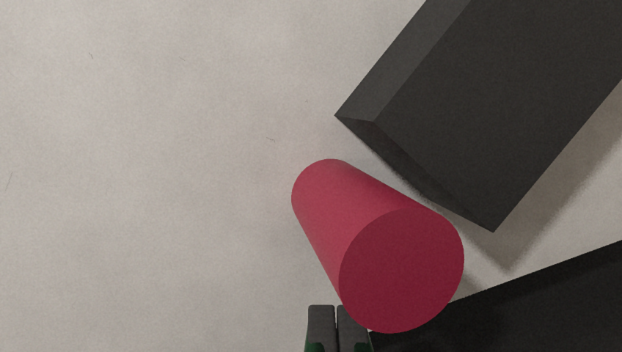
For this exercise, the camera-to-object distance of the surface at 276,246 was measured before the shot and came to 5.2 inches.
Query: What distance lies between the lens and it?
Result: 5.2 inches, going by the figure you gave.
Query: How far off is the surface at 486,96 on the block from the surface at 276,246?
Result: 3.5 inches
